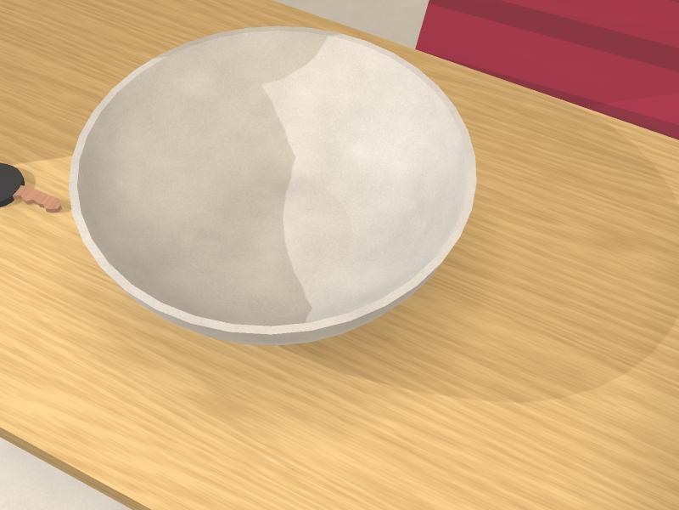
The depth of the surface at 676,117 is 40.9 centimeters.
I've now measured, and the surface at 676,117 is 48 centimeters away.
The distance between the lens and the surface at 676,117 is 48 centimeters.
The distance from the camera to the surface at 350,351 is 36.4 centimeters.
